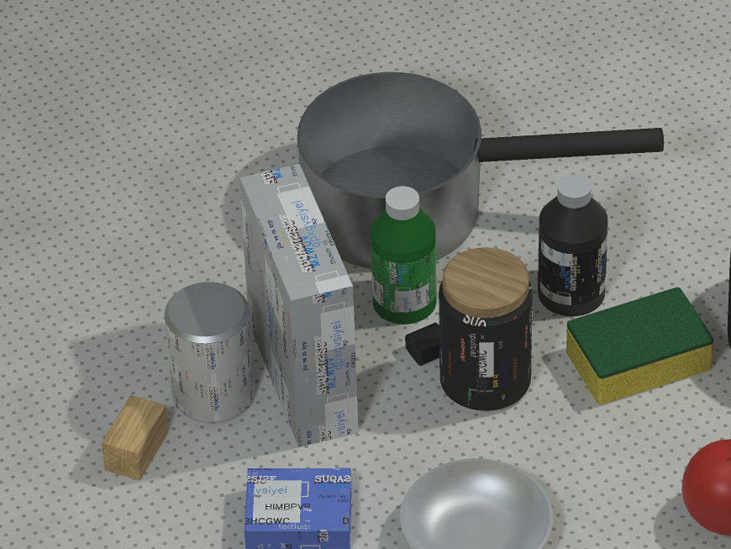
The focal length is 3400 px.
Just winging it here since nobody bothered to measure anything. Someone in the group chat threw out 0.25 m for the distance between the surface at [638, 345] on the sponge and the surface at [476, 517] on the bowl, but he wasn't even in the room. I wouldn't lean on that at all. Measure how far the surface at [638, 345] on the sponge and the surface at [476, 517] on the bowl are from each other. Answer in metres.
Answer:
0.22
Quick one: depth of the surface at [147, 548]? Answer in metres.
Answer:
2.91
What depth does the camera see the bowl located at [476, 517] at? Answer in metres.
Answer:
2.92
